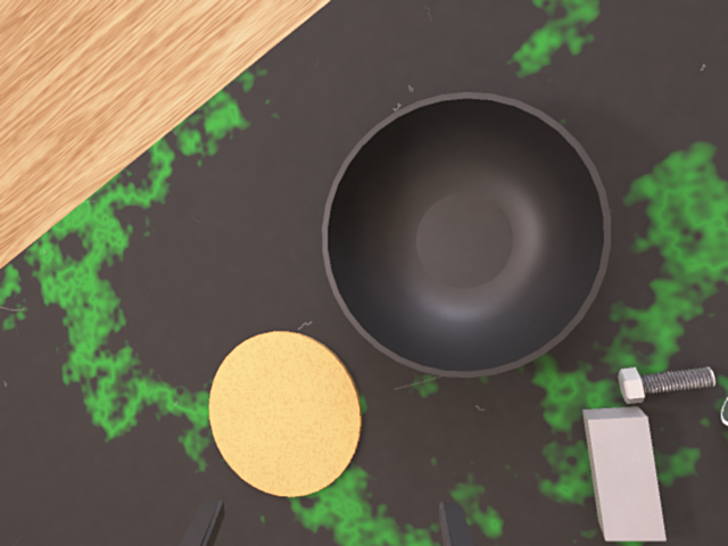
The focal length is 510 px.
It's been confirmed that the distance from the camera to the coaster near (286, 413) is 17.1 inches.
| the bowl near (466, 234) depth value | 15.4 inches |
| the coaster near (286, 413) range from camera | 17.1 inches |
